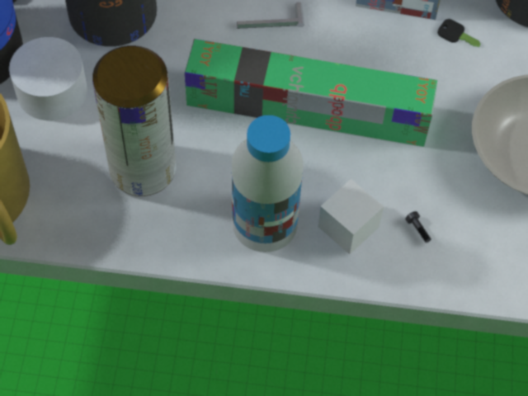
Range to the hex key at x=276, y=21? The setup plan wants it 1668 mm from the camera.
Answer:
The depth is 1013 mm.
